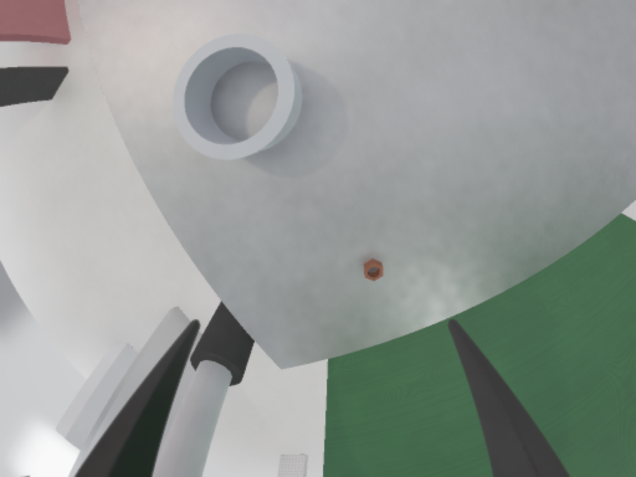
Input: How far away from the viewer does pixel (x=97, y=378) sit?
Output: Along the camera's viewing axis, pixel (x=97, y=378) is 120.4cm out.
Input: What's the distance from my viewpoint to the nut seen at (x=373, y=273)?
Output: Along the camera's viewing axis, the nut seen at (x=373, y=273) is 26.3cm out.
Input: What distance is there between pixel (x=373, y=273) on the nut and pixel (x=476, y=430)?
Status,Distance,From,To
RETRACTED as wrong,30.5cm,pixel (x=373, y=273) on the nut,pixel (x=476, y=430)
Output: Between pixel (x=373, y=273) on the nut and pixel (x=476, y=430), the distance is 32.5cm.
